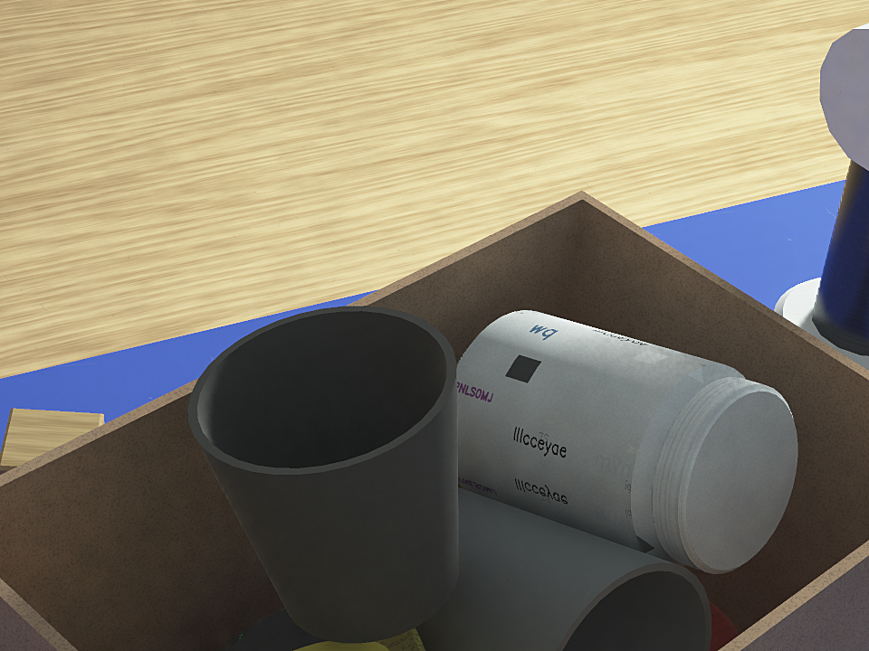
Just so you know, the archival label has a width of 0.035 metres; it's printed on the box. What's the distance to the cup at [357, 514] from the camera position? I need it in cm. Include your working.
Physical size ≈ 7.6 cm
Edges: (242, 528), (457, 414)
Apparent size = √((457 - 242)² + (528 - 414)²) = 243 px
Focal length ≈ 2100 px
Distance from the camera = focal length · physical size / apparent size = 2100 · 7.6 / 243 = 65.7 cm
